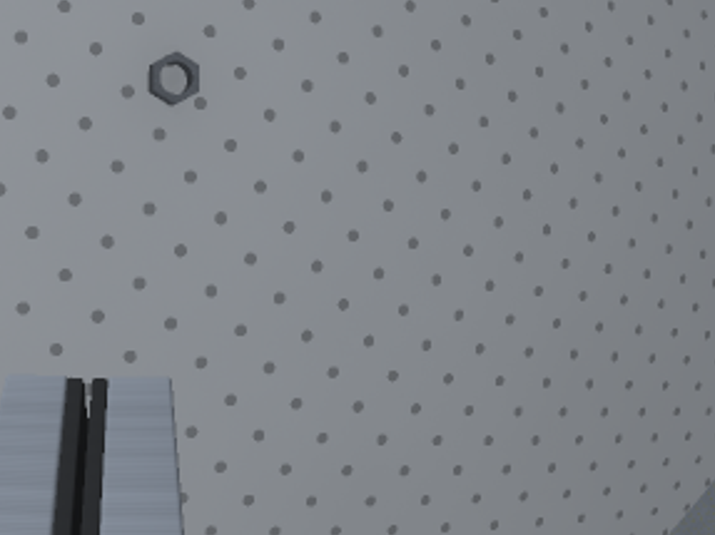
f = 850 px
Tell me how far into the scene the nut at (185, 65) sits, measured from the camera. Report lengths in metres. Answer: 0.167
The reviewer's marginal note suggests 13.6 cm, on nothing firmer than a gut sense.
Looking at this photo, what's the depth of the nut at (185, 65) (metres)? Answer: 0.167
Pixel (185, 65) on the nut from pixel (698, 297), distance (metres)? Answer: 0.167
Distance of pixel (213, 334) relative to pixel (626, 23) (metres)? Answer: 0.141
